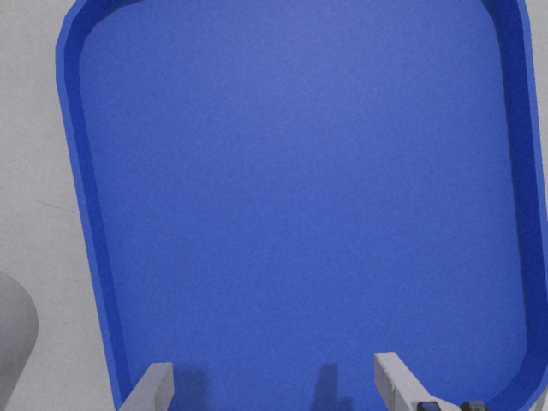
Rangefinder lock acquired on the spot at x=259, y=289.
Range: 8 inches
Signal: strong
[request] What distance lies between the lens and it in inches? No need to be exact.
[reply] 8 inches
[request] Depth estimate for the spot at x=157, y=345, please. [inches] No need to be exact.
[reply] 8 inches
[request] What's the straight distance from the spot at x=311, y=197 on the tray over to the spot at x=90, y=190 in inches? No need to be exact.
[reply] 4 inches
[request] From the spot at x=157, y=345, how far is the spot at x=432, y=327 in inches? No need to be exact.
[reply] 6 inches
